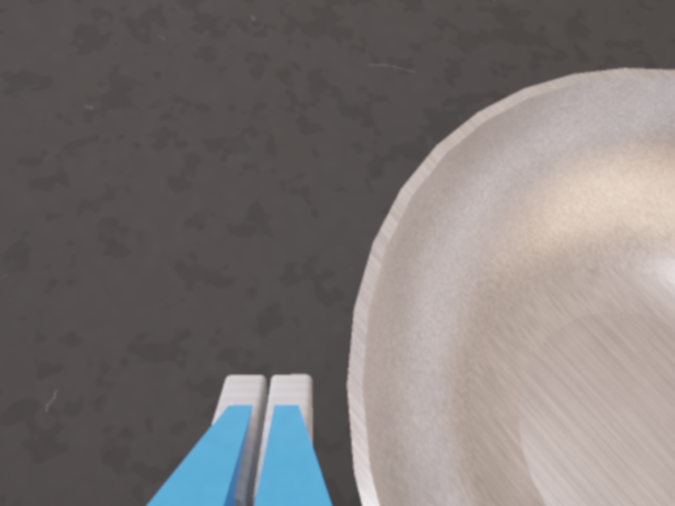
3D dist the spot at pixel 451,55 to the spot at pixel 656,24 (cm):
9
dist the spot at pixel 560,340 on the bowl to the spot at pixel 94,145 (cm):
16
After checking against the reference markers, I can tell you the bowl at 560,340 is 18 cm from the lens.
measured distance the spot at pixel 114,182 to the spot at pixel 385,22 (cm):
12
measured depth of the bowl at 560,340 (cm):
18
